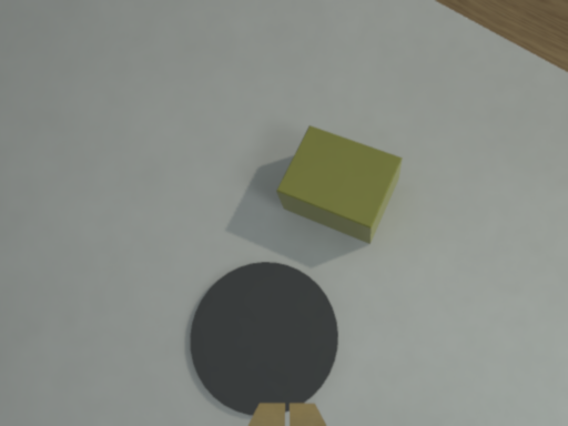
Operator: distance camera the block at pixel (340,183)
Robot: The depth is 31 centimetres.
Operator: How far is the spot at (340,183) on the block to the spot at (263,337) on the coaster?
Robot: Roughly 11 centimetres in a straight line.
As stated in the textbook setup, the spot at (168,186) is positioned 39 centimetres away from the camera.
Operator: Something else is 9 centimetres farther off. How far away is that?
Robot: It works out to 48 centimetres.
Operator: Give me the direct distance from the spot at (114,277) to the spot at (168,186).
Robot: It comes to 8 centimetres.
